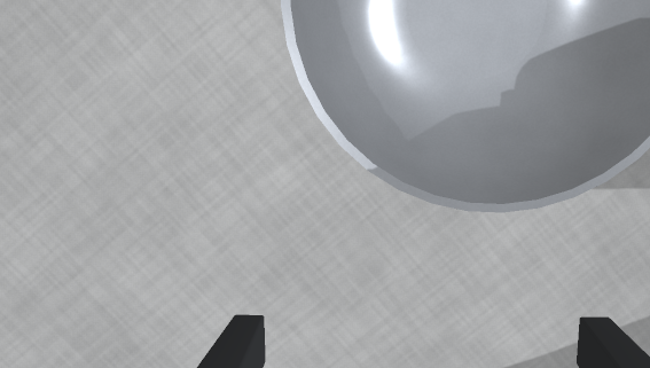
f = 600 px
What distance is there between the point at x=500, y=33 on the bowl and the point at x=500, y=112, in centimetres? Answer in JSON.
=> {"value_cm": 3.1}
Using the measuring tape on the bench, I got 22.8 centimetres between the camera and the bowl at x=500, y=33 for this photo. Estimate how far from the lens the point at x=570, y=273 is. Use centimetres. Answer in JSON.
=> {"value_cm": 25.2}
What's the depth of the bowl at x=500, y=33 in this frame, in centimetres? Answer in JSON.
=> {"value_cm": 22.8}
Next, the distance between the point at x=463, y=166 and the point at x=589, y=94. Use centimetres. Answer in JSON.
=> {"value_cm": 5.5}
